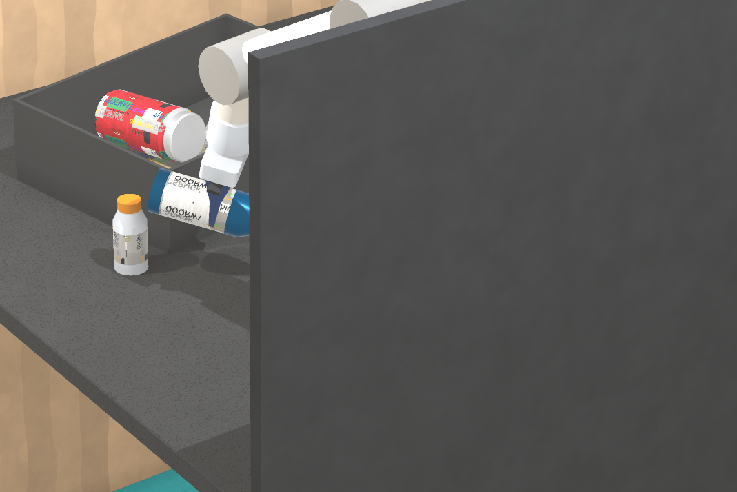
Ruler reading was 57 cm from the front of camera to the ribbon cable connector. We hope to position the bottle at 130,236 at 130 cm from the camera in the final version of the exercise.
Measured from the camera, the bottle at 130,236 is 323 cm away.
